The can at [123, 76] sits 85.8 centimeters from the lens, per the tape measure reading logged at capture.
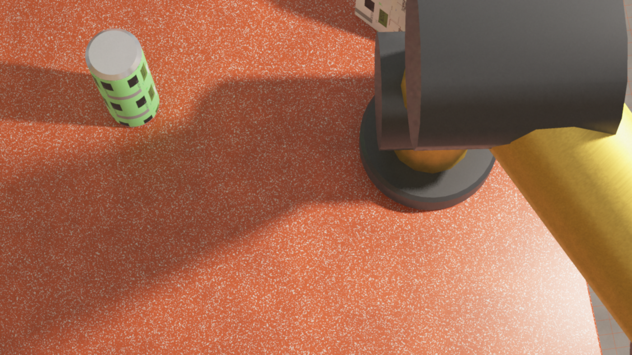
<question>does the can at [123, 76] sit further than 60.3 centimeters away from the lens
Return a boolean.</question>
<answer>true</answer>
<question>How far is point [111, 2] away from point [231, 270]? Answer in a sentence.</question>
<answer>I get 25.5 centimeters.</answer>
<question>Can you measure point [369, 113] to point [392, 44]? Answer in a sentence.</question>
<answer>It comes to 13 centimeters.</answer>
